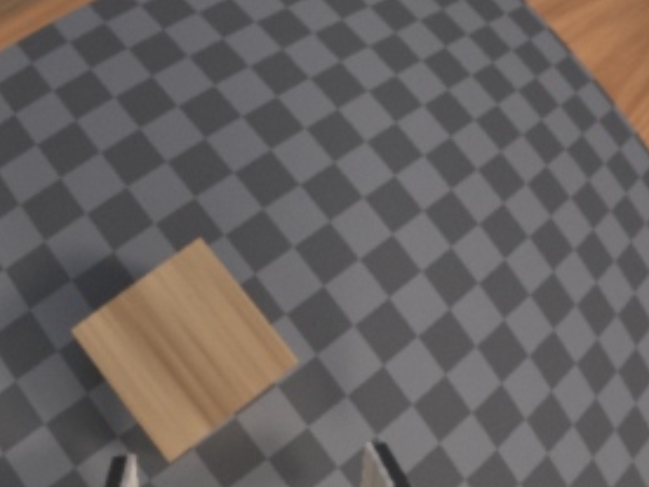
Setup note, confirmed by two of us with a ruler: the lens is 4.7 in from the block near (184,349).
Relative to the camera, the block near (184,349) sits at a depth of 4.7 in.
